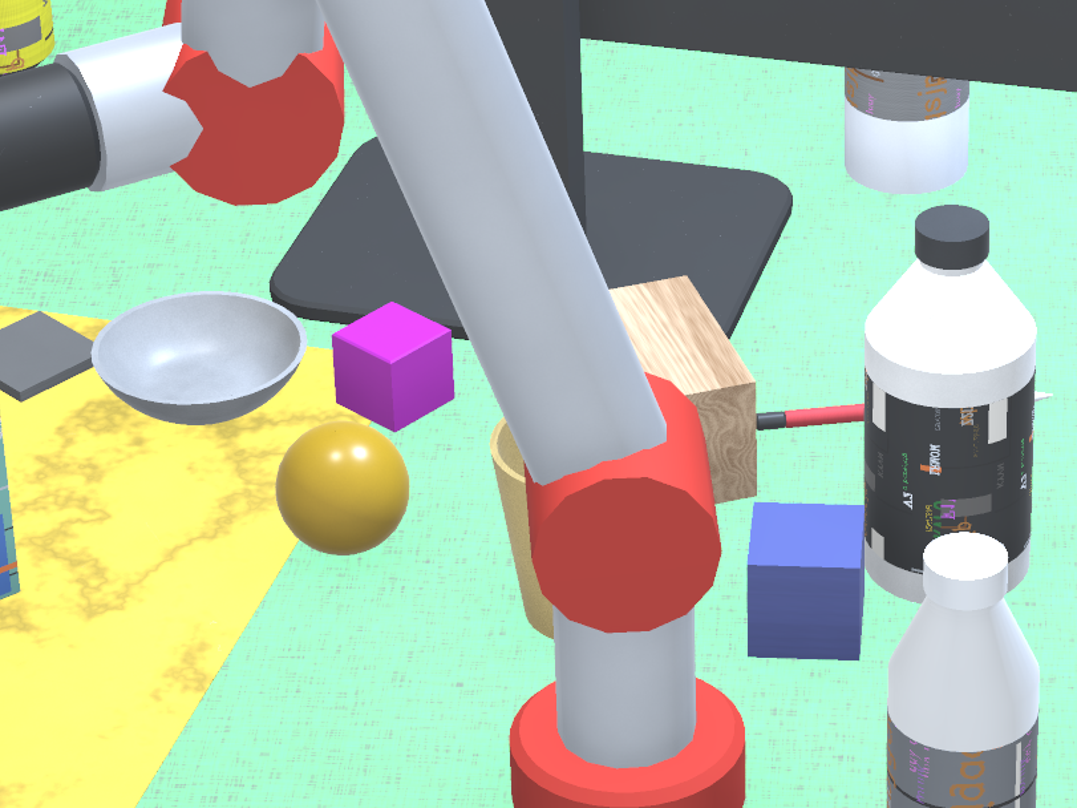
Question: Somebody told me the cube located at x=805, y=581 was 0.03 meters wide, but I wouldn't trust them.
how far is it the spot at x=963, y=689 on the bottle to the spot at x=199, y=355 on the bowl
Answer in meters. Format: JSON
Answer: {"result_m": 0.54}

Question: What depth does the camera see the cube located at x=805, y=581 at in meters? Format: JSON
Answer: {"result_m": 1.76}

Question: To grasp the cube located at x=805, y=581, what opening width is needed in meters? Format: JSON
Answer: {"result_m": 0.05}

